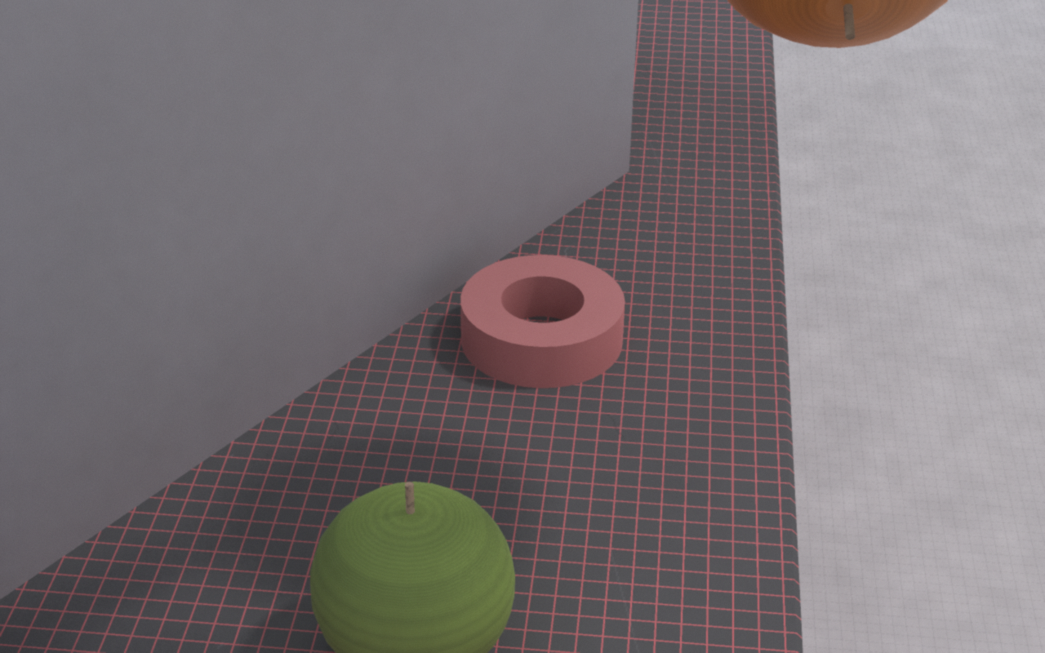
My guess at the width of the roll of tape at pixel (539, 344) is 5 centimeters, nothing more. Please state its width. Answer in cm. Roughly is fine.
~6 centimeters
